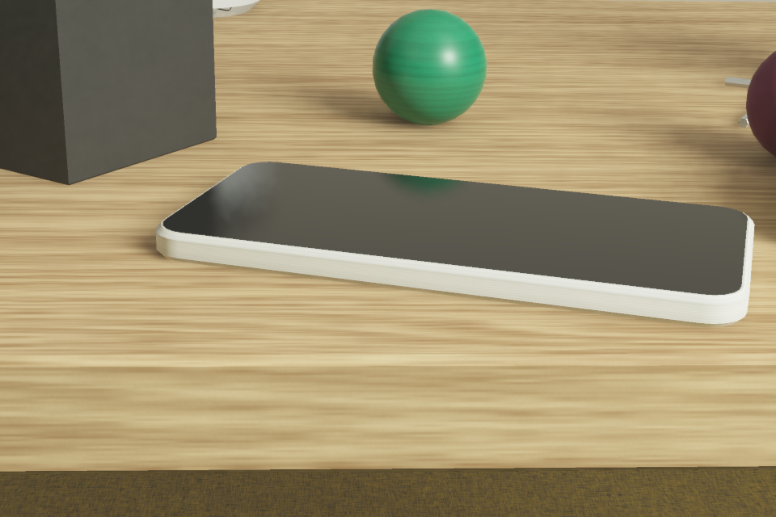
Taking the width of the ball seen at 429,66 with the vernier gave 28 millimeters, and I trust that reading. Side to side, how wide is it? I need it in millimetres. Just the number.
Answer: 28
